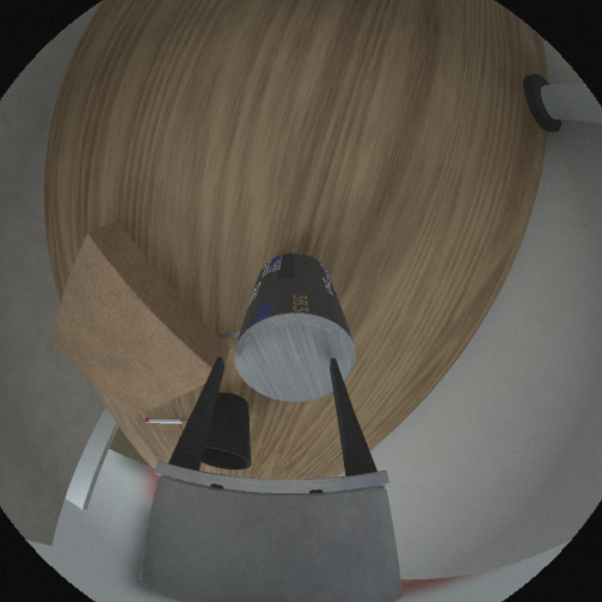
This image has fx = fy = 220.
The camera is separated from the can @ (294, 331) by 11 centimeters.
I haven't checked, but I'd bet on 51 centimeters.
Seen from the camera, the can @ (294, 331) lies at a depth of 11 centimeters.
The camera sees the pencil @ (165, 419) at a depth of 35 centimeters.
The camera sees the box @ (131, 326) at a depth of 18 centimeters.
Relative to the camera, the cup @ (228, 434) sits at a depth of 24 centimeters.
